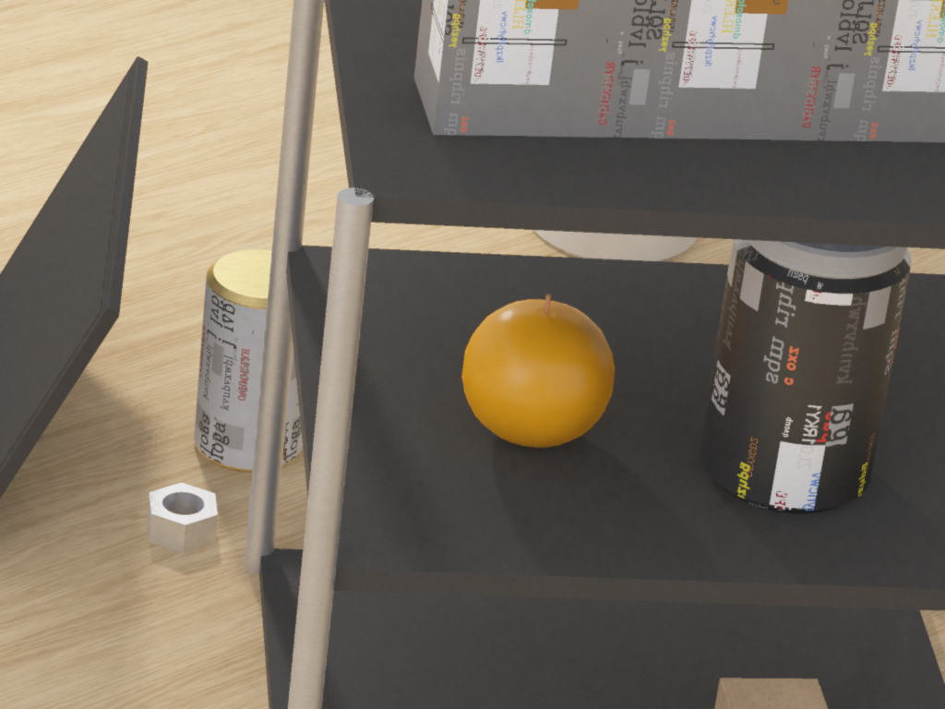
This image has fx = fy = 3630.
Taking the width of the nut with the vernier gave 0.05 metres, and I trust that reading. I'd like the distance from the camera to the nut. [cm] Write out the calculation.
Actual span ≈ 5.0 cm, as given
Opposite edges: (147, 515), (216, 520)
Apparent span = sqrt((216 - 147)^2 + (520 - 515)^2) = 69 px
Distance = focal length * actual span / apparent span = 3630 * 5.0 / 69 = 263.0 cm
